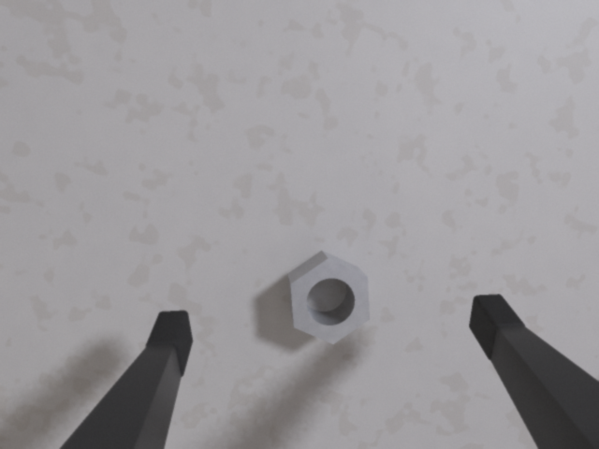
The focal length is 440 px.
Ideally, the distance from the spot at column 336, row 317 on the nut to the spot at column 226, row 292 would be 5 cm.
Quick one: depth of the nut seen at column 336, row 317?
I'd estimate 15.3 cm.
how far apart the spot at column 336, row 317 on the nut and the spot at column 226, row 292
The distance is about 4 cm.
